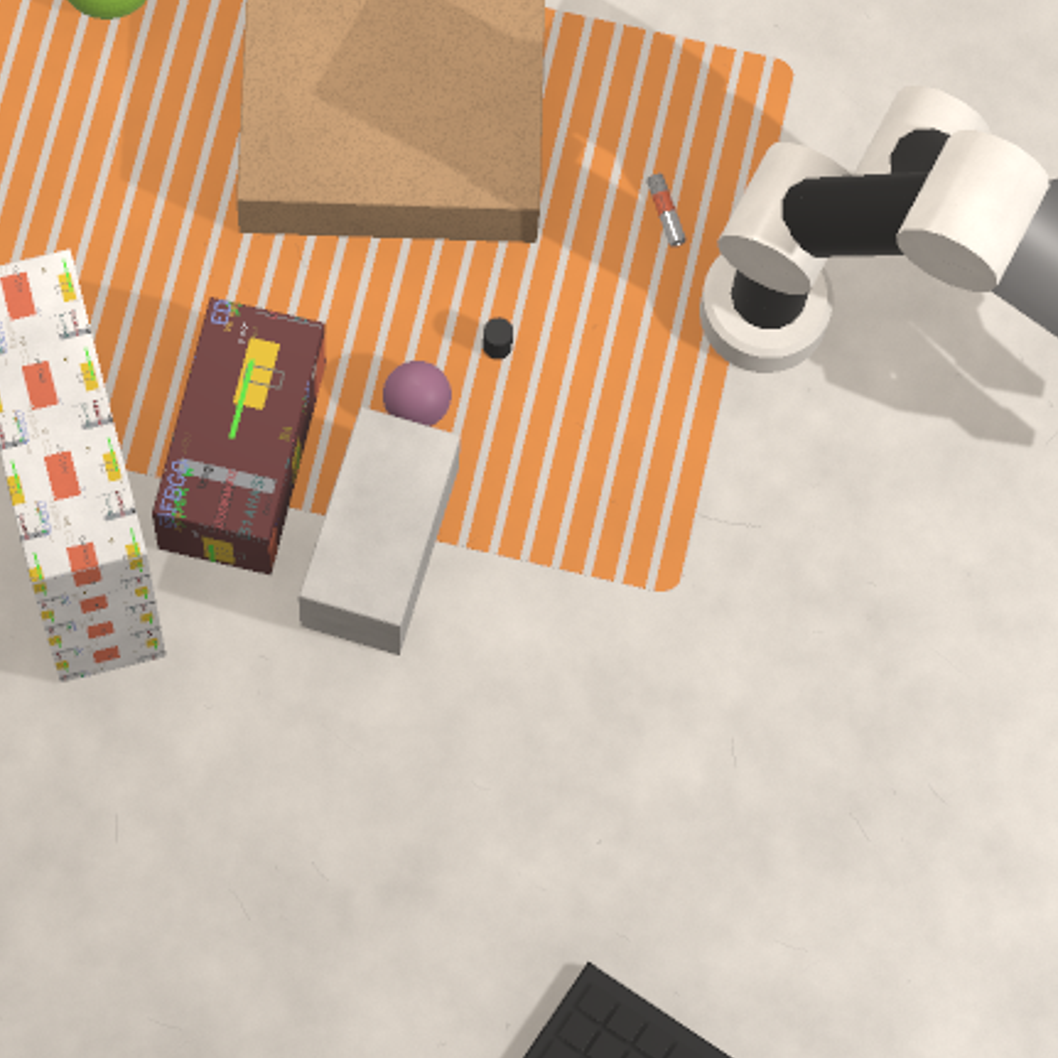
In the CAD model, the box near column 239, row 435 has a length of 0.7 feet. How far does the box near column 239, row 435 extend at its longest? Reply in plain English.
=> The answer is 0.7 feet.
